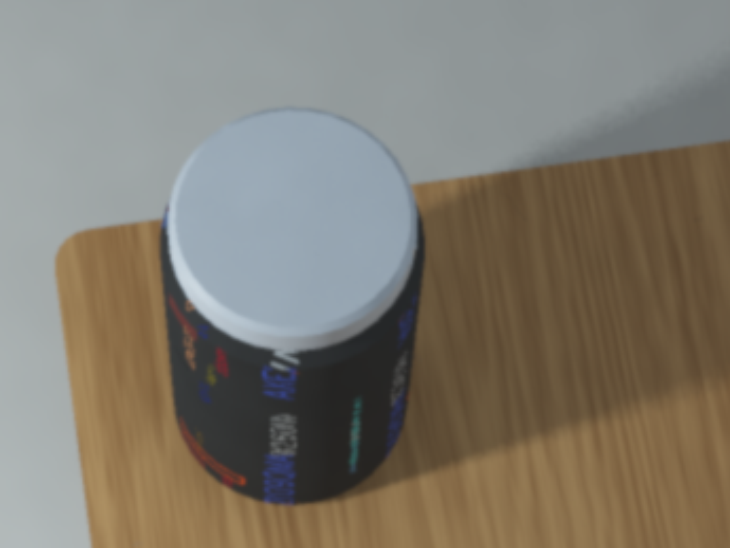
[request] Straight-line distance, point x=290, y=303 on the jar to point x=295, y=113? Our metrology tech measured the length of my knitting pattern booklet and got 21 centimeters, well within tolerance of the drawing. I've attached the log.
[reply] about 5.8 centimeters
